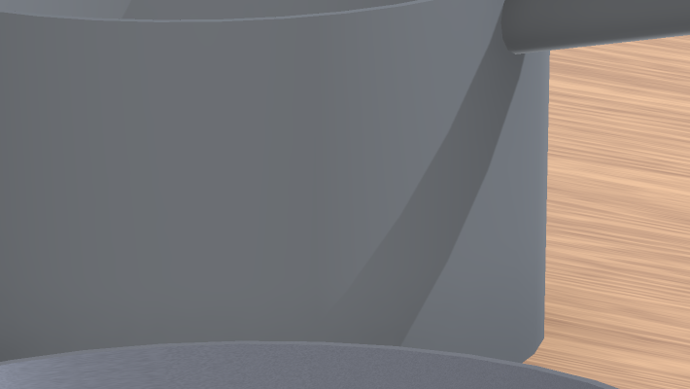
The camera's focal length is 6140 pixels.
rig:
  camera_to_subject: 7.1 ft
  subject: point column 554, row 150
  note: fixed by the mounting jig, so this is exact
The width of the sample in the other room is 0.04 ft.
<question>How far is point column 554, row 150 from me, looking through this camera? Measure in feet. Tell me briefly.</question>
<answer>The camera is 7.1 ft from point column 554, row 150.</answer>
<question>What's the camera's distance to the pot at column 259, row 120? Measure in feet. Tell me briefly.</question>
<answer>The camera is 5.9 ft from the pot at column 259, row 120.</answer>
